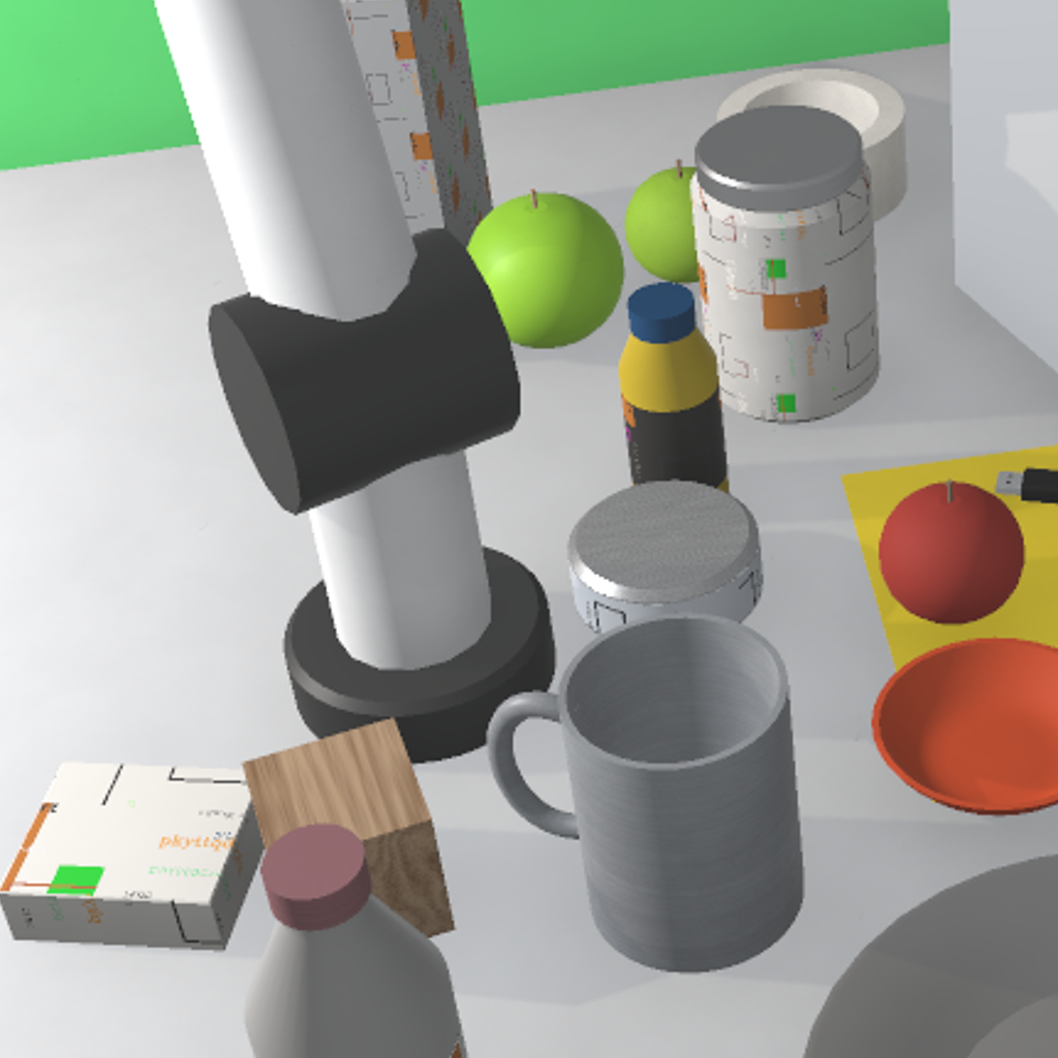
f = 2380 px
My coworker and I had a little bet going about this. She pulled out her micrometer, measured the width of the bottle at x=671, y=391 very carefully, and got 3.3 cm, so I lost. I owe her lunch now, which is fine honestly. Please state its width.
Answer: Based on your figure, 3.3 cm.
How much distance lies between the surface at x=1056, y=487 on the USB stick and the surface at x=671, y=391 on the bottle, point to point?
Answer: 13.7 cm
